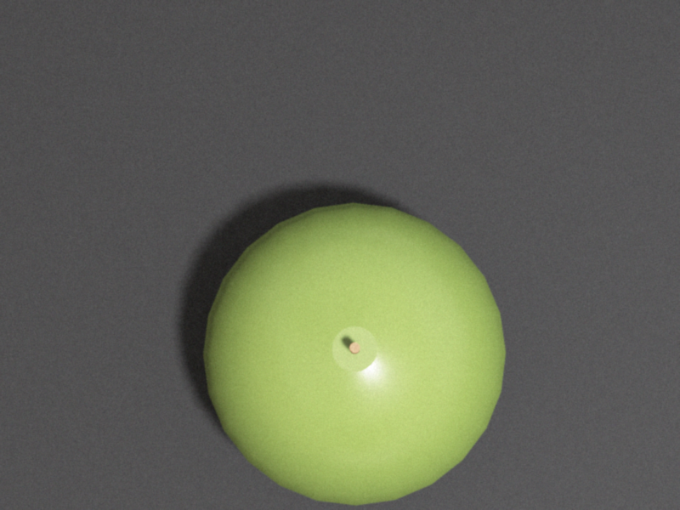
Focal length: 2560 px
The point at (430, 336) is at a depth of 640 mm.
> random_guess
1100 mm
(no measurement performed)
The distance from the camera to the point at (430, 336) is 640 mm.
